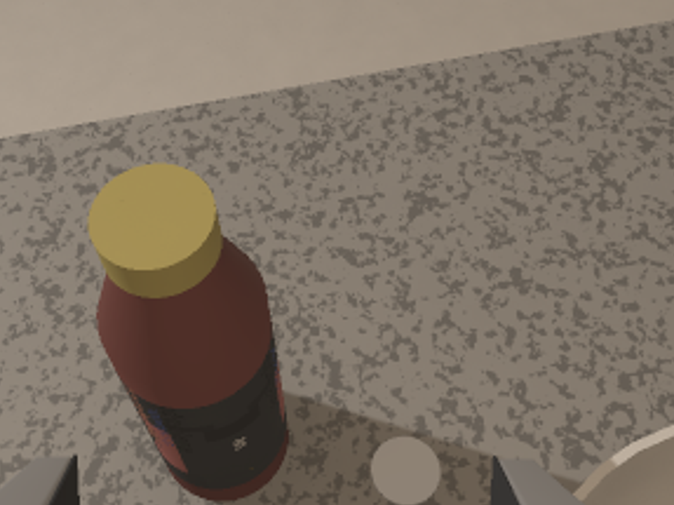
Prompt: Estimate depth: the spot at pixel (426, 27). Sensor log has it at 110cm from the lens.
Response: 110cm

